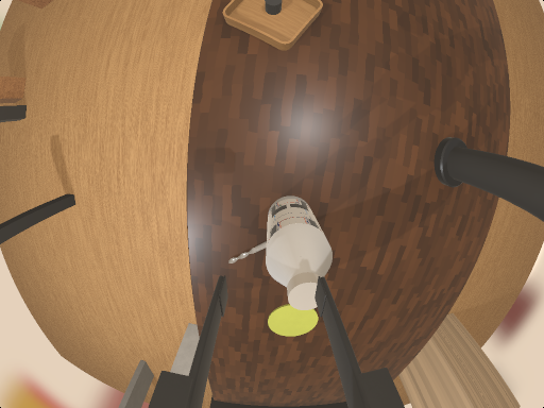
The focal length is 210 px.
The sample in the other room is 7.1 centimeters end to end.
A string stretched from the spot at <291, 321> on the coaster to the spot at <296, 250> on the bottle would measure 28.2 centimeters.
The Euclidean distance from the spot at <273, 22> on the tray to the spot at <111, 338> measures 282.2 centimeters.
